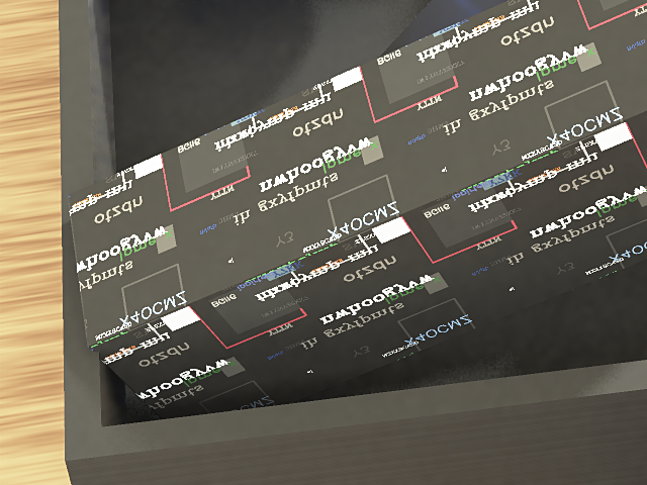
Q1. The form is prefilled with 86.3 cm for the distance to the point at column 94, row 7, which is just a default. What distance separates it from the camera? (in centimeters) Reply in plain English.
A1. Roughly 74.6 cm.

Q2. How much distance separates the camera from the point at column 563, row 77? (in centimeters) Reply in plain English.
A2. Depth: 57.3 cm.

